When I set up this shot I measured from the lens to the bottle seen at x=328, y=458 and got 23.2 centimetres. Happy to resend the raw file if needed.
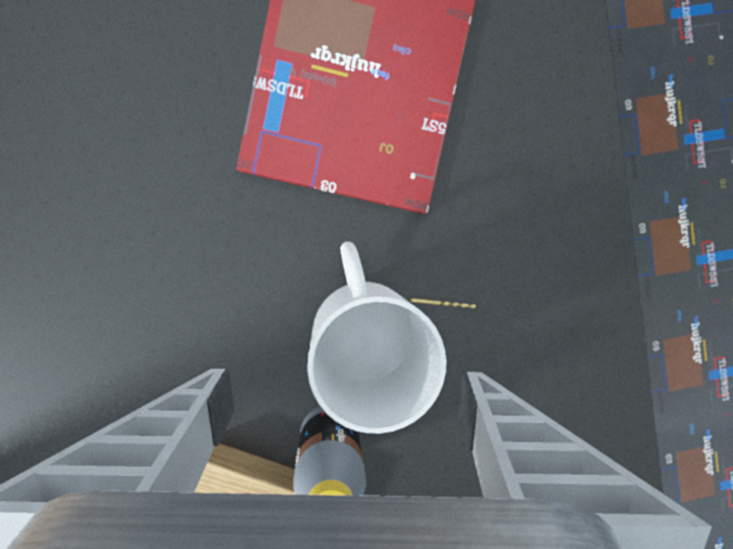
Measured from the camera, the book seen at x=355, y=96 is 27.9 centimetres away.
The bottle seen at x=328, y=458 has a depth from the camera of 23.2 centimetres.
